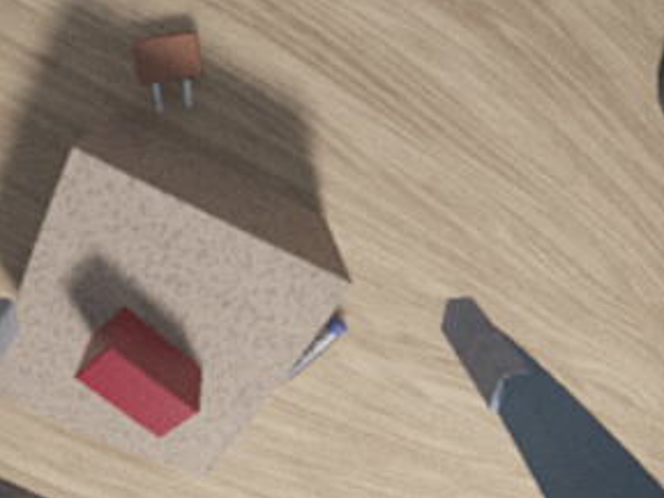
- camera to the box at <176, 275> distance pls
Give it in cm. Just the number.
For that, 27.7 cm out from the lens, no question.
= 27.7
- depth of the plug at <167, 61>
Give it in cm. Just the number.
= 30.4
